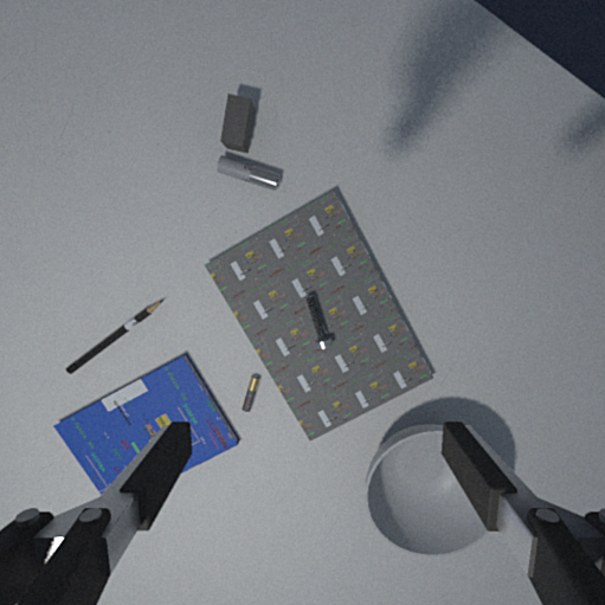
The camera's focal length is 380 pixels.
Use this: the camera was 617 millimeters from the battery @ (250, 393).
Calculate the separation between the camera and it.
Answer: 617 millimeters
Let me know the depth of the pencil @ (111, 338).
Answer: 616 millimeters
